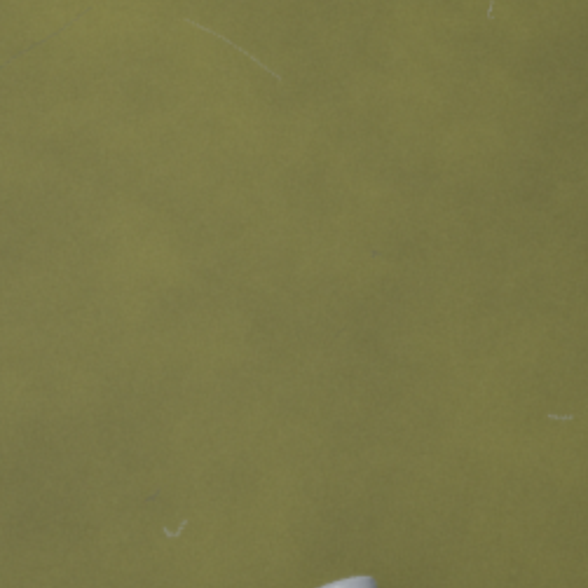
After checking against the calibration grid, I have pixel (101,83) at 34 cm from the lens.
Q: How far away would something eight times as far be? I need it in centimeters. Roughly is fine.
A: 272 cm
